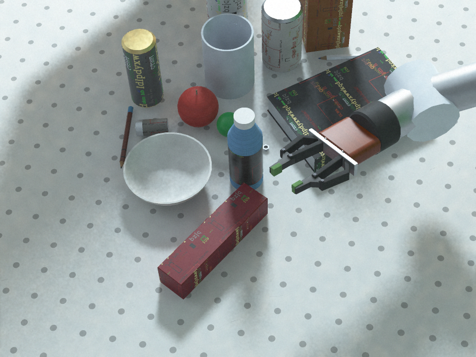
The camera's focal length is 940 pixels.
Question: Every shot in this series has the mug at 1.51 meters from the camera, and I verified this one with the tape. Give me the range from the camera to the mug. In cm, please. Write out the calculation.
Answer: Depth = 151.0 cm (from the question)
No estimate is needed, so the answer is 151.0 cm.
